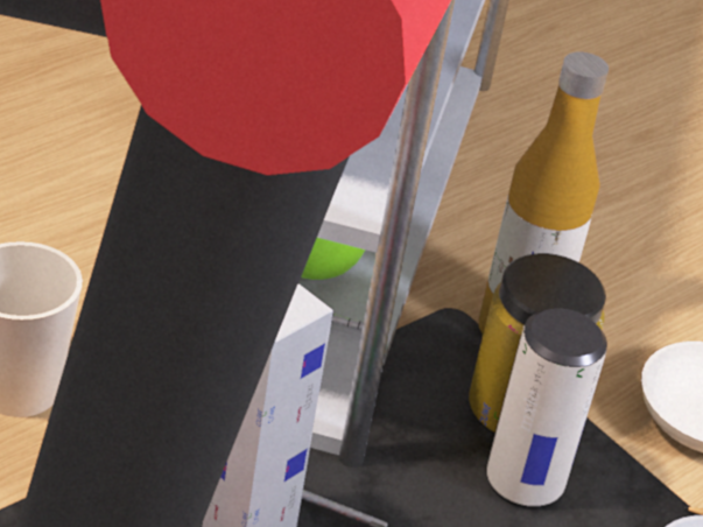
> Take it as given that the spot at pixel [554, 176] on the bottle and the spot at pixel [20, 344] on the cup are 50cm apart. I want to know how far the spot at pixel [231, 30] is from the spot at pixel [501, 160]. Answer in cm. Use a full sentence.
Measured in 3D, the distance from the spot at pixel [231, 30] to the spot at pixel [501, 160] is 125cm.
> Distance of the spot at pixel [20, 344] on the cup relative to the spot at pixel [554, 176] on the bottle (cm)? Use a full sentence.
Going straight from the spot at pixel [554, 176] on the bottle to the spot at pixel [20, 344] on the cup covers 50cm.
